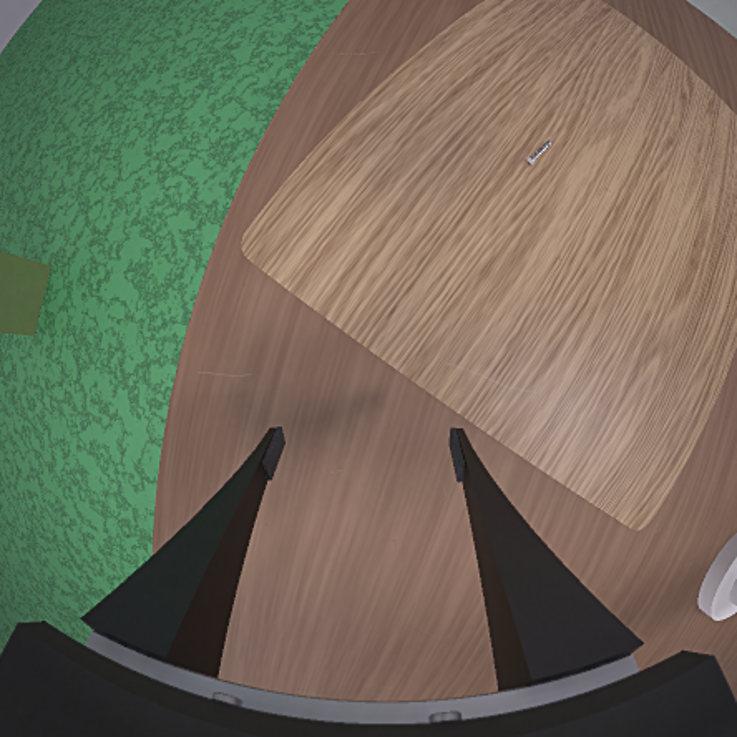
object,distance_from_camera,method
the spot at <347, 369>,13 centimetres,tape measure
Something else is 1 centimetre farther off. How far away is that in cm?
14 centimetres
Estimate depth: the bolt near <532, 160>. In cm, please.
12 centimetres
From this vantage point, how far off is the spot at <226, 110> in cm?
72 centimetres
